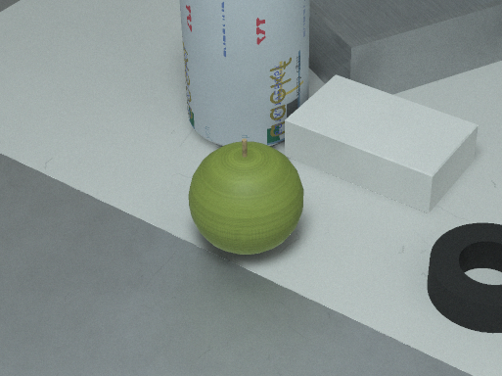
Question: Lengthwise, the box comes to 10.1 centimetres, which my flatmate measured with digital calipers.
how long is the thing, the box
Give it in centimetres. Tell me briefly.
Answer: 10.1 centimetres.

